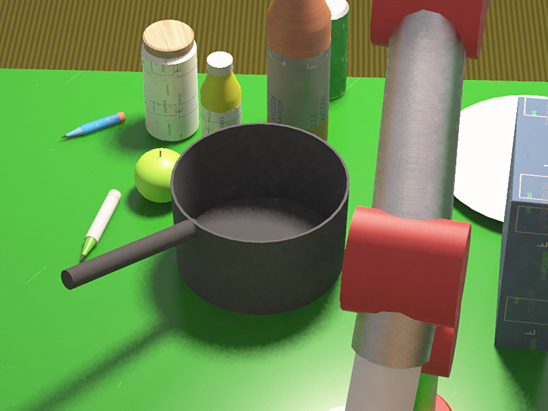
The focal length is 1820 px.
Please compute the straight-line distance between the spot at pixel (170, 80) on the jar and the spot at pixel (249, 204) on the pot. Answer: 0.18m
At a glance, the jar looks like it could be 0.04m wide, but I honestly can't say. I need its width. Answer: 0.06m
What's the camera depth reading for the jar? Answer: 2.18m
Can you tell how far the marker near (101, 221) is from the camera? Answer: 2.12m
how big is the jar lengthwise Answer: 0.15m
